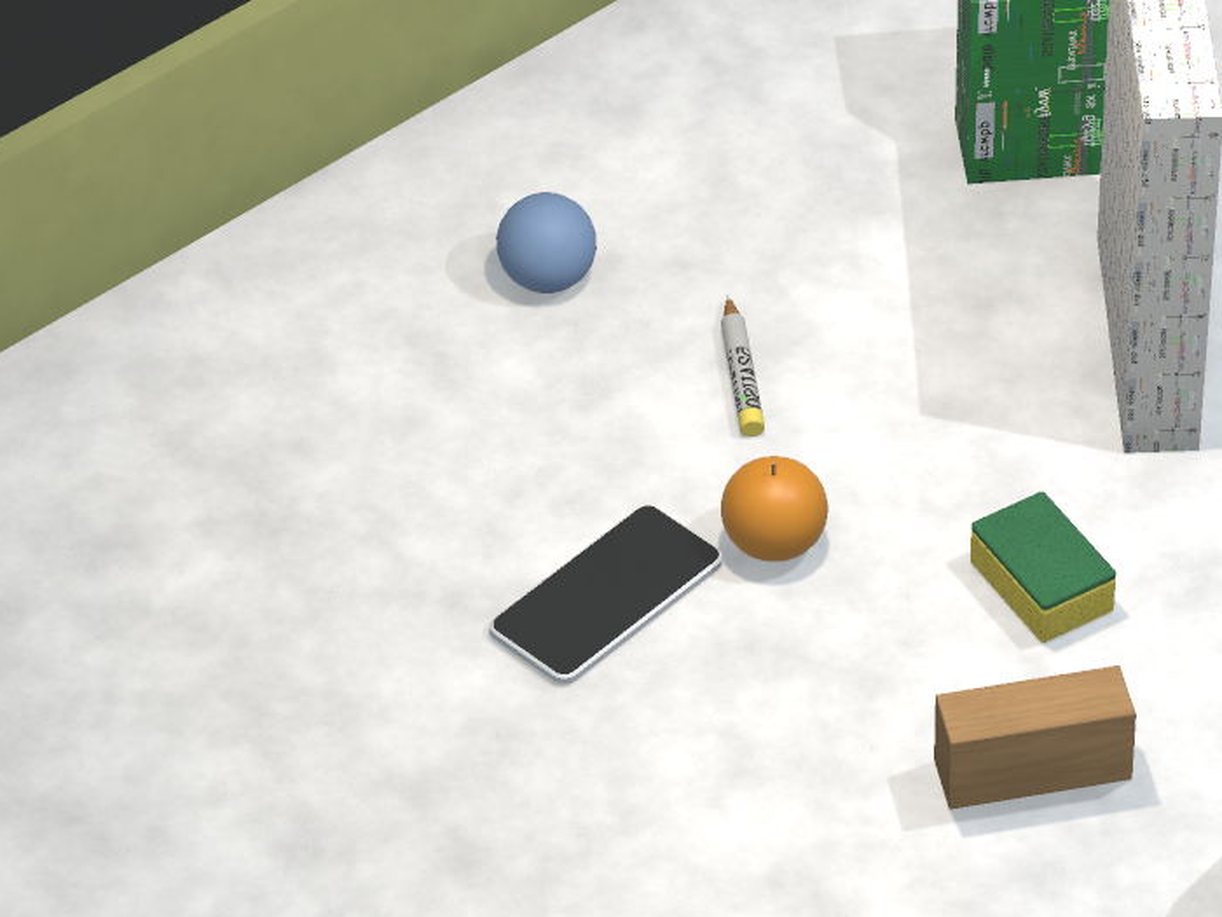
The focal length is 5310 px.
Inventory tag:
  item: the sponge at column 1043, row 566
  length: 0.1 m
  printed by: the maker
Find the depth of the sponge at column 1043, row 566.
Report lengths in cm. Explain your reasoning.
Physical size: about 10.0 cm (your figure)
Edge pixels: (995, 512), (1090, 620)
Size in the image = sqrt((1090 - 995)^2 + (620 - 512)^2) = 144 px
Depth = focal length * physical size / size in the image = 5310 * 10.0 / 144 = 368.8 cm
